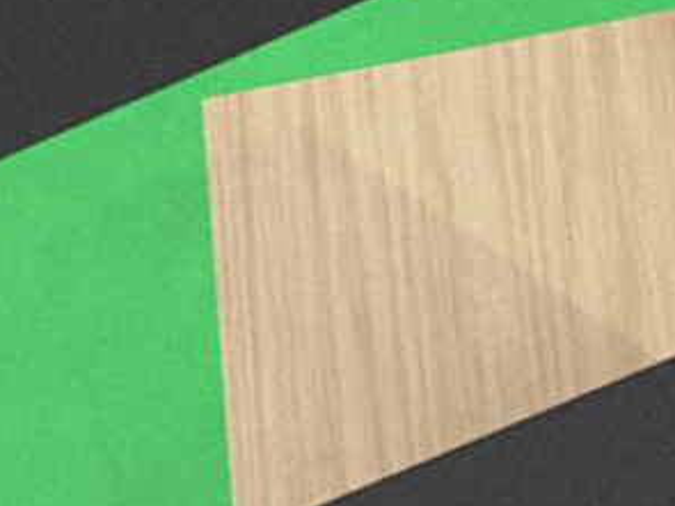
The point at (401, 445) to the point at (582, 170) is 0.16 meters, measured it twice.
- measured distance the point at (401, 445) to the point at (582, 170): 0.16 meters.
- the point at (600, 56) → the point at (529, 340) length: 0.14 meters.
